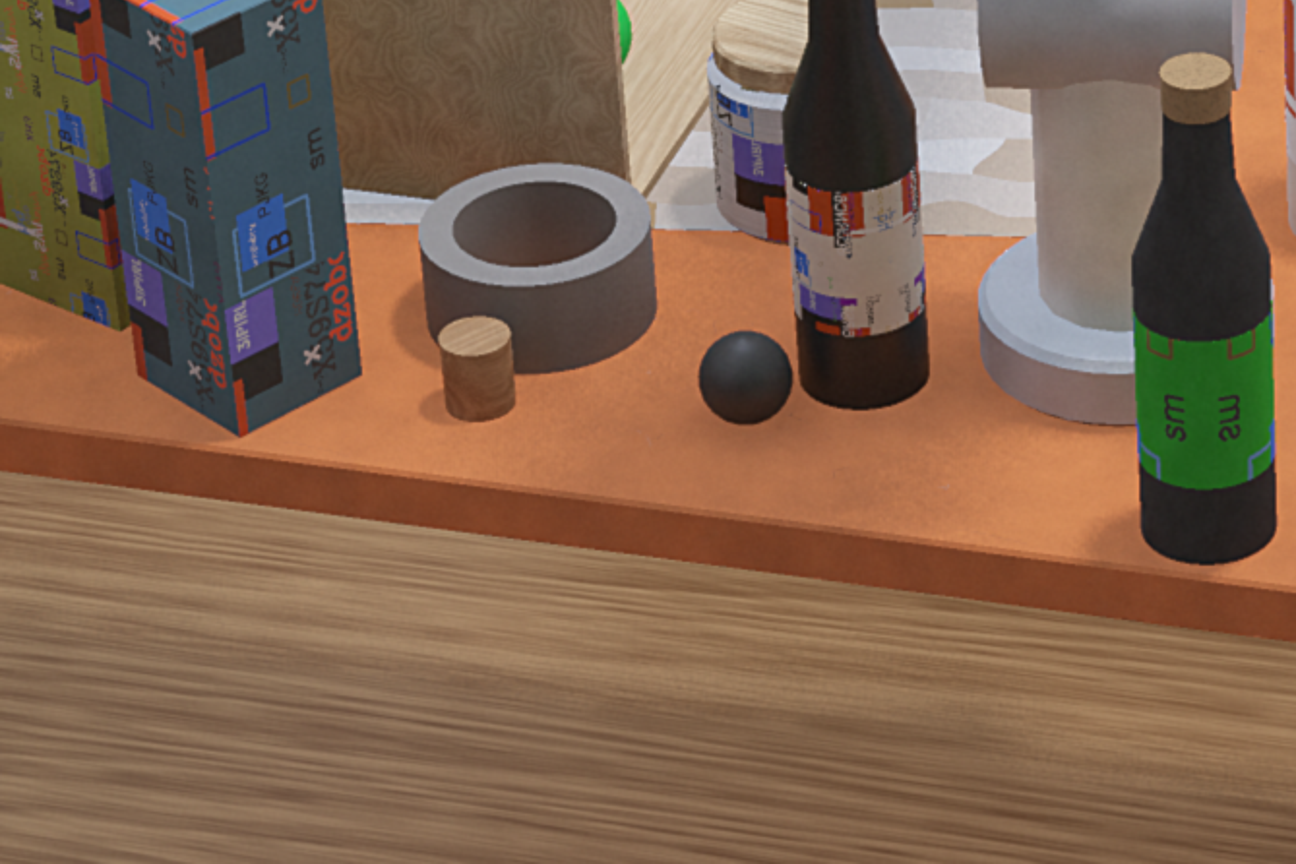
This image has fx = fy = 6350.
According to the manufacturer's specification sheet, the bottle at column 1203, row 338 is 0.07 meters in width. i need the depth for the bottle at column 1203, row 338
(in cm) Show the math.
True size = 7.0 cm (your figure)
Edge pixels: (1134, 310), (1272, 307)
Size in pixels = √((1272 - 1134)² + (310 - 307)²) = 138 px
Depth = focal length × true size / size in pixels = 6350 × 7.0 / 138 = 322.1 cm
